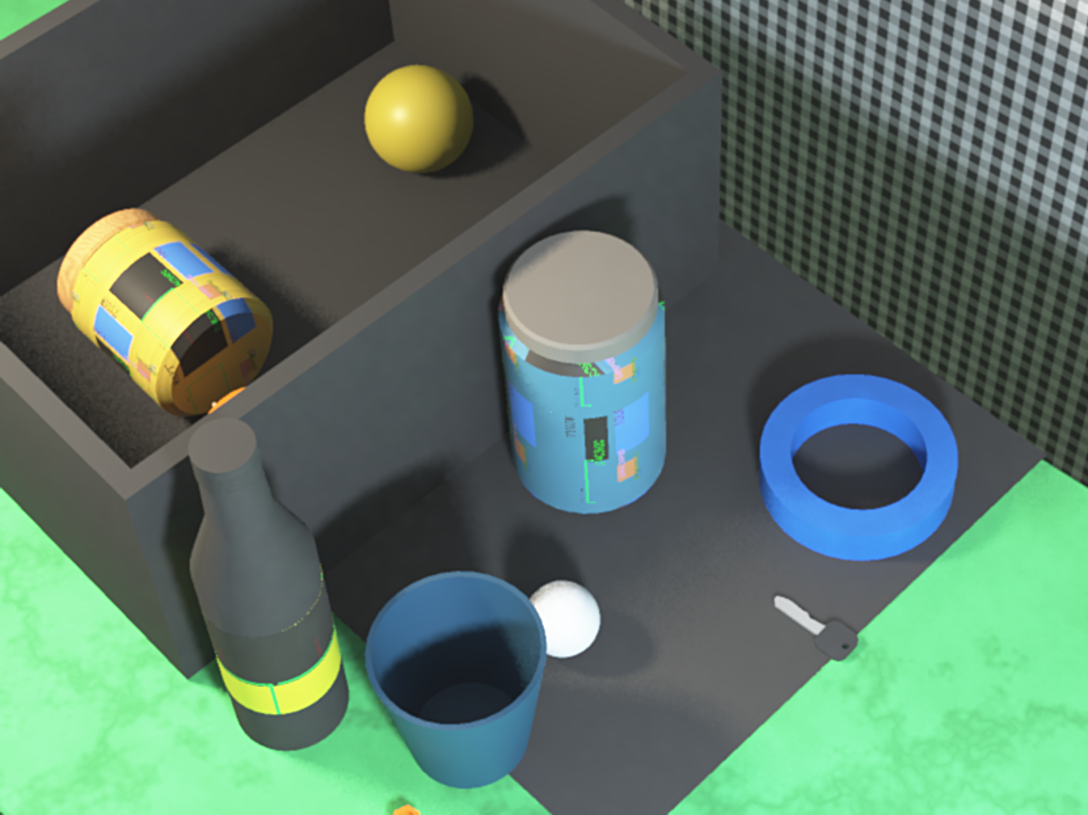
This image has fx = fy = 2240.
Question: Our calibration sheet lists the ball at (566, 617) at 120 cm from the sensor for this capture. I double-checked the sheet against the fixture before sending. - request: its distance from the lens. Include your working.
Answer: Depth = 120.0 cm (from the question)
So the depth is 120.0 cm.
